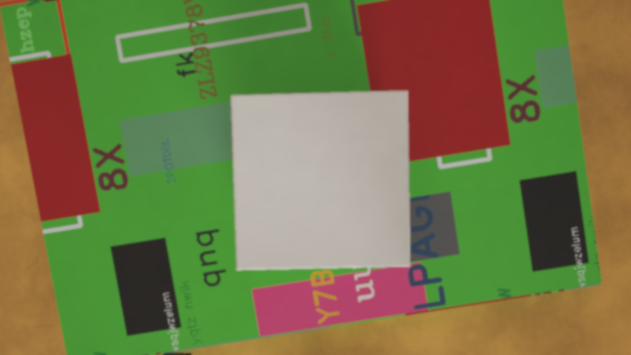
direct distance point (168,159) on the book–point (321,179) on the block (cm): 7
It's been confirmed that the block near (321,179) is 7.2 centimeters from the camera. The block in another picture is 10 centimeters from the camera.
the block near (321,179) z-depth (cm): 7.2
